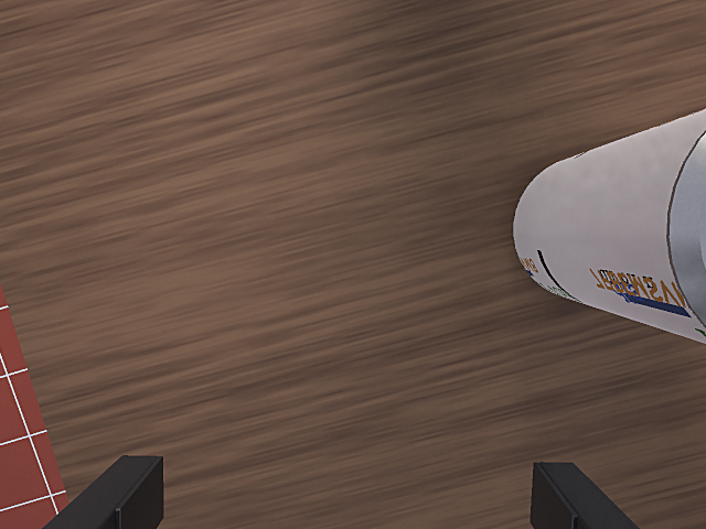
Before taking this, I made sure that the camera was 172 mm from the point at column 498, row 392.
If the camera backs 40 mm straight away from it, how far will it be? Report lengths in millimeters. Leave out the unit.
212
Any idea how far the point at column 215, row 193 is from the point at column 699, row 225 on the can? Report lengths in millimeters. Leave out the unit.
140
